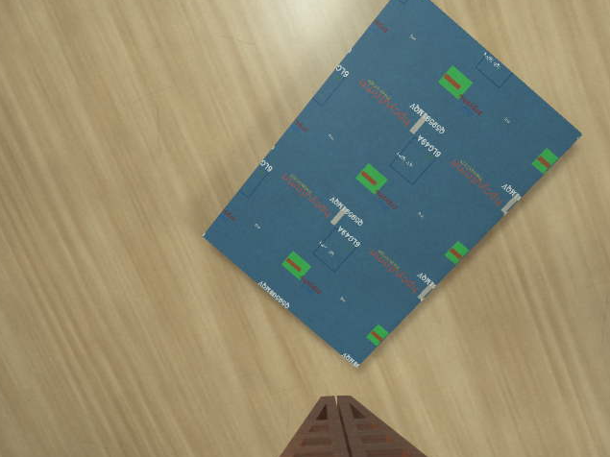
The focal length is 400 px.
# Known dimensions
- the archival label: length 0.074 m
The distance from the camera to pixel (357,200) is 0.23 m.
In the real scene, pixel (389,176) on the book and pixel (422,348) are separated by 0.11 m, point to point.
